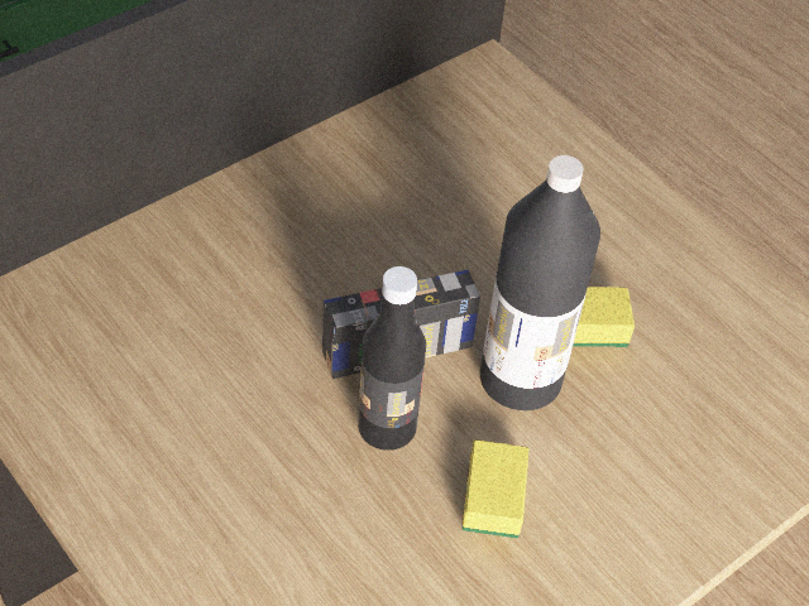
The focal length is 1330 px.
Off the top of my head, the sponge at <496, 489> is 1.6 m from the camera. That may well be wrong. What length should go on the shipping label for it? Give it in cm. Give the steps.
Distance ≈ 129.0 cm
Edges: (491, 535), (501, 443)
Apparent size = √((501 - 491)² + (535 - 443)²) = 93 px
Physical size = distance × apparent size / focal length = 129.0 × 93 / 1330 = 9.0 cm
